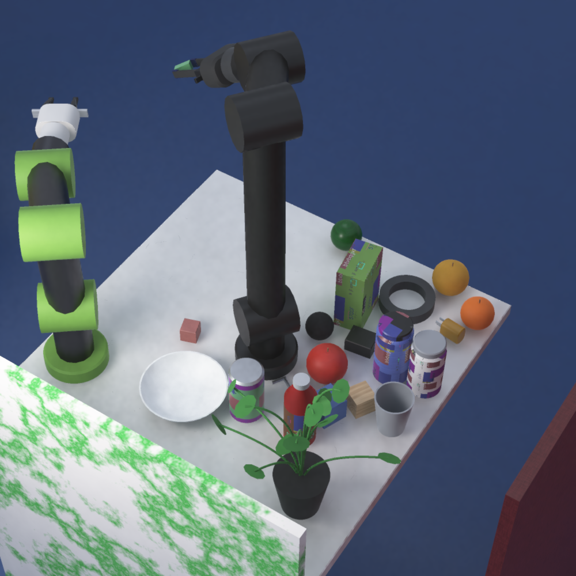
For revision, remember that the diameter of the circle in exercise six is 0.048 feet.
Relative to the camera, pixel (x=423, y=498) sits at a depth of 10 feet.
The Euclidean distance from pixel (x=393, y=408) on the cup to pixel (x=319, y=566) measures 1 foot.
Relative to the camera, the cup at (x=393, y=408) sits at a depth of 8 feet.
